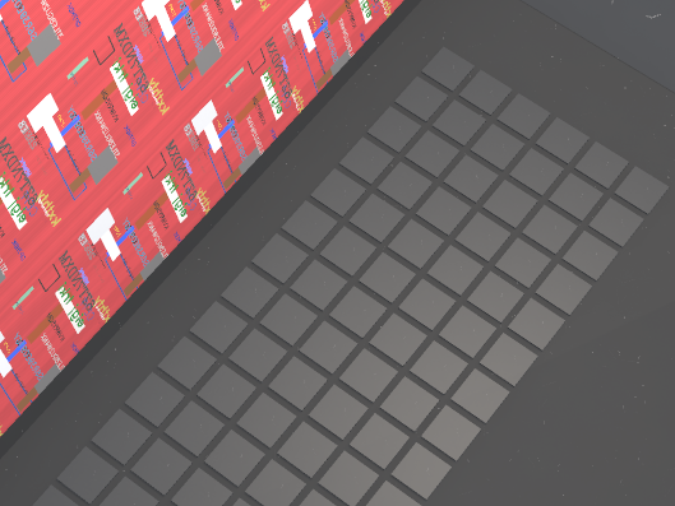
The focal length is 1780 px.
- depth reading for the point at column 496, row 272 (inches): 27.4
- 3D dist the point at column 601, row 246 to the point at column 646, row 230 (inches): 0.8
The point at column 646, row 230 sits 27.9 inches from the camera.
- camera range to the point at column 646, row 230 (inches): 27.9
